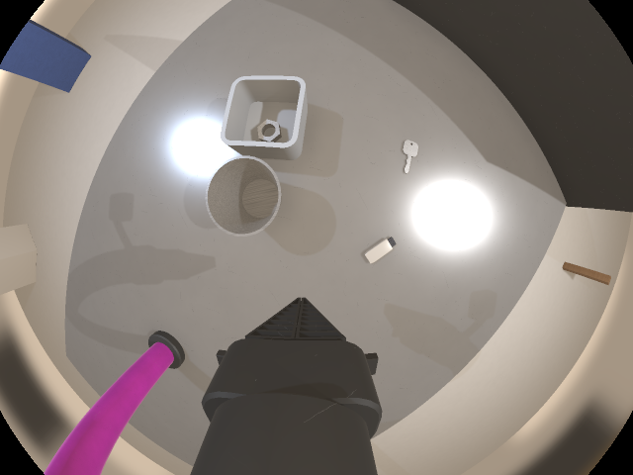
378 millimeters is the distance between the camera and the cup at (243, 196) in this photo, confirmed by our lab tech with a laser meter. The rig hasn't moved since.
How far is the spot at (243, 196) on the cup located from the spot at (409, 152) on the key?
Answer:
Straight line: 311 millimeters.
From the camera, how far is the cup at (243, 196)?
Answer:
It's 378 millimeters away.
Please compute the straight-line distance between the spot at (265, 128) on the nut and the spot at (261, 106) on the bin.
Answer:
It comes to 51 millimeters.
